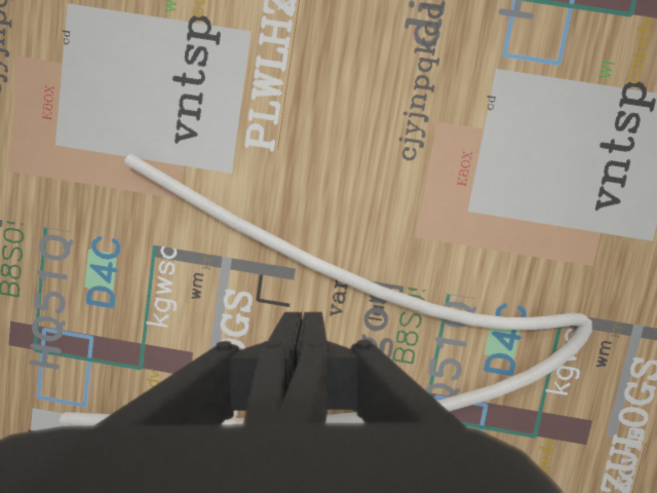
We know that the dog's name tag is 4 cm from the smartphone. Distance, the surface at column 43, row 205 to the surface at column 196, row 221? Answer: about 7.8 cm
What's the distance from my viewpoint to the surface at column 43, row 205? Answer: about 18 cm
